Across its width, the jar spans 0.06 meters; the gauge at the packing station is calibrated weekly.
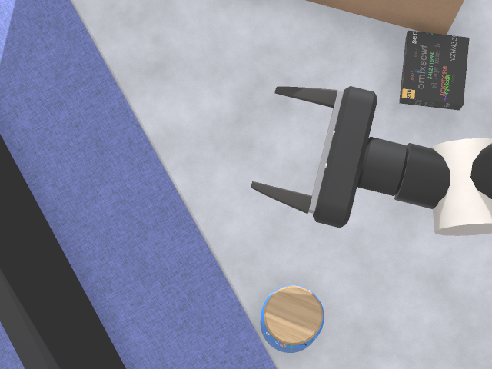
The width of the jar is 0.06 meters.
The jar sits 1.124 meters from the camera.
